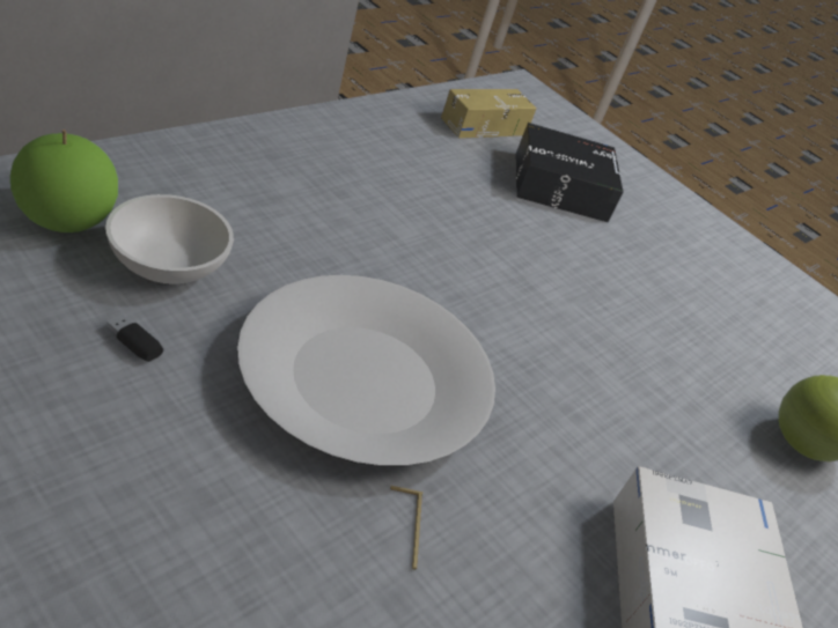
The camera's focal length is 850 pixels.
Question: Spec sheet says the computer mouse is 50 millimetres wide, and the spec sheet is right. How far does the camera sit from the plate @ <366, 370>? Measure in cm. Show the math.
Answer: Physical size ~ 17.2 cm
Edges: (241, 334), (492, 406)
Size in the image = sqrt((492 - 241)**2 + (406 - 334)**2) = 261 px
Depth = focal length * physical size / size in the image = 850 * 17.2 / 261 = 56.0 cm
